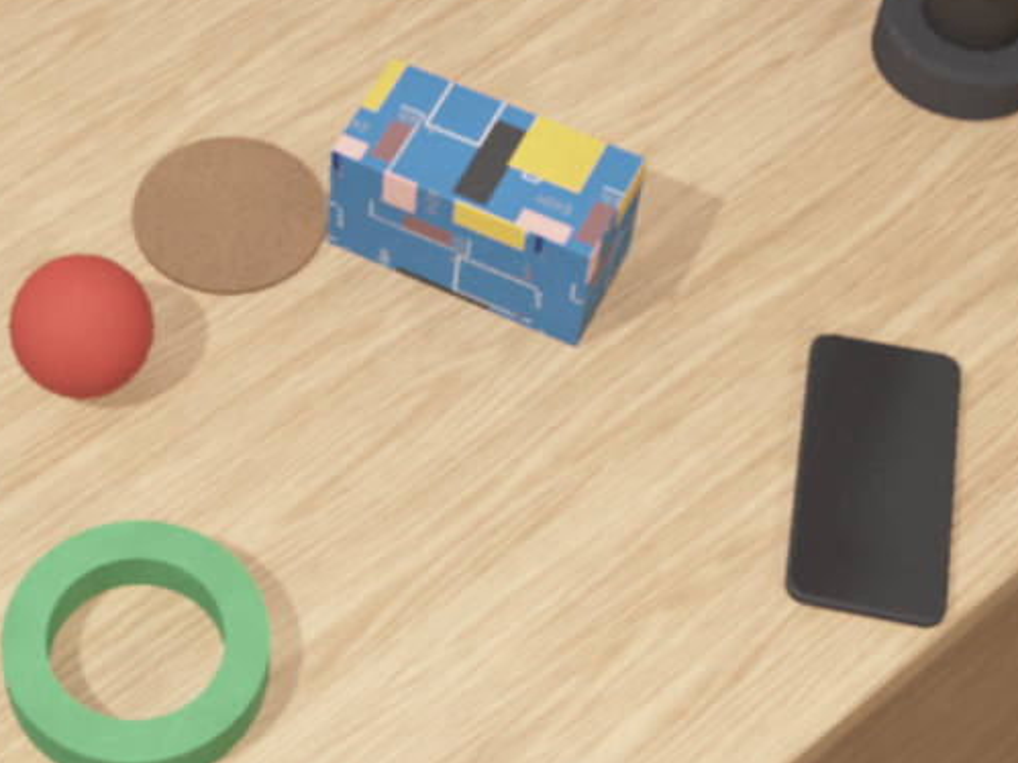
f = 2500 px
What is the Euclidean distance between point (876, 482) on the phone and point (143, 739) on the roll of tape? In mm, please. 350
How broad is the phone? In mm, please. 70
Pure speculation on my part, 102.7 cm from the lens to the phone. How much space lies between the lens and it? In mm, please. 1119
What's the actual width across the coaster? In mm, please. 94
